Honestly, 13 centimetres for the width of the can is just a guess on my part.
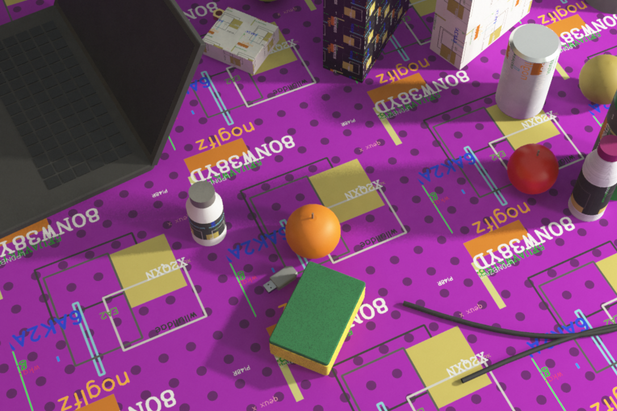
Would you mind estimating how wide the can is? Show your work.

Distance from the camera ≈ 122.8 cm
Opposite edges: (503, 65), (552, 77)
Apparent span = sqrt((552 - 503)^2 + (77 - 65)^2) = 50 px
Focal length ≈ 960 px
True span = distance from the camera * apparent span / focal length = 122.8 * 50 / 960 = 6.4 cm
